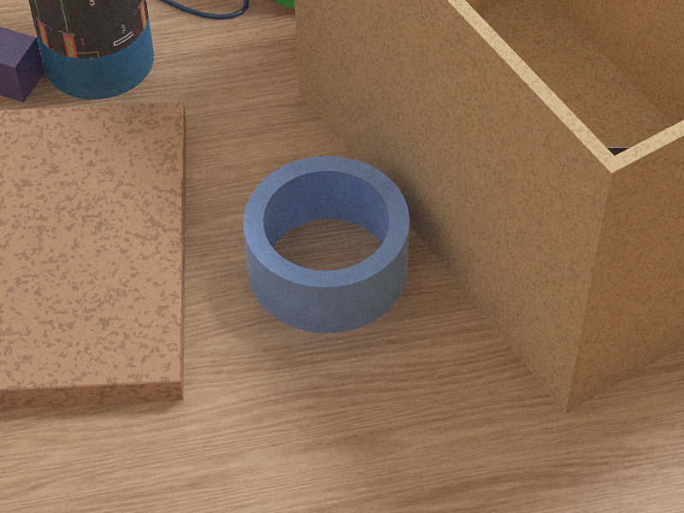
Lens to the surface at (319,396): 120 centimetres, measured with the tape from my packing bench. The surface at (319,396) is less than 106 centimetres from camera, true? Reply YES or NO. NO
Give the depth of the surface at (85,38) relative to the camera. The depth is 131.8 centimetres.
